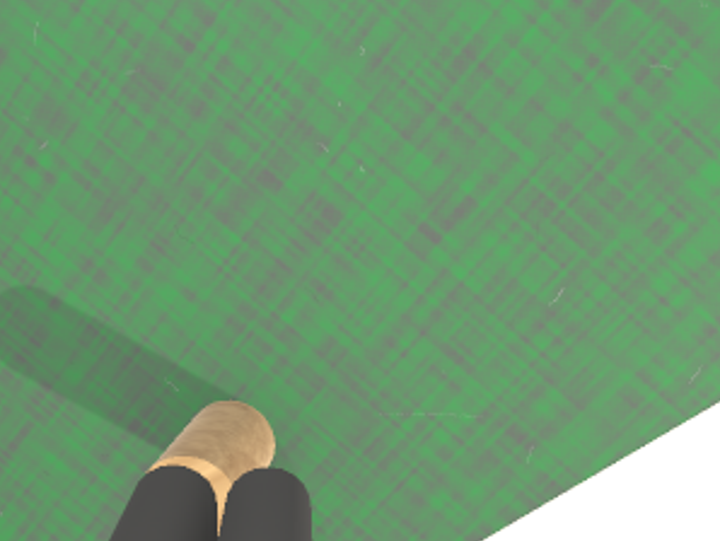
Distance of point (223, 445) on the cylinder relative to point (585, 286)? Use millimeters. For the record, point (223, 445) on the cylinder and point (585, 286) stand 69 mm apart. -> 69 mm
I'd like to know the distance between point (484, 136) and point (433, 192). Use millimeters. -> about 12 mm
